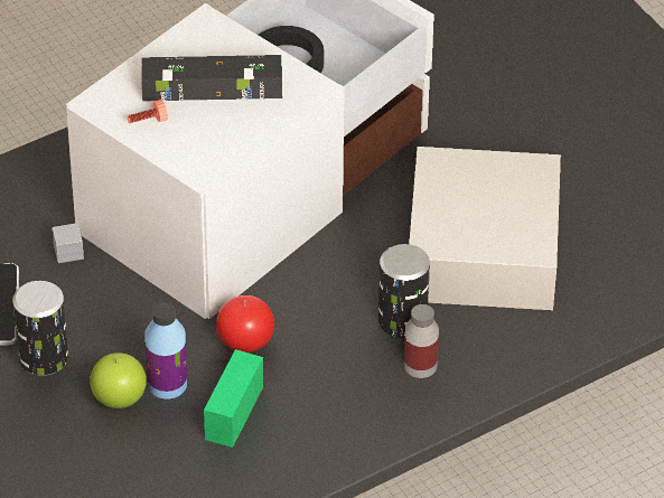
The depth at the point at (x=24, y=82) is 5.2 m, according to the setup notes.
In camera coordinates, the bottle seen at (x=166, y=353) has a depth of 3.6 m.
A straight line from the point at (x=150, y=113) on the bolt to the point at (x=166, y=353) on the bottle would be 0.3 m long.
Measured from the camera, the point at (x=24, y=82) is 5.2 m away.
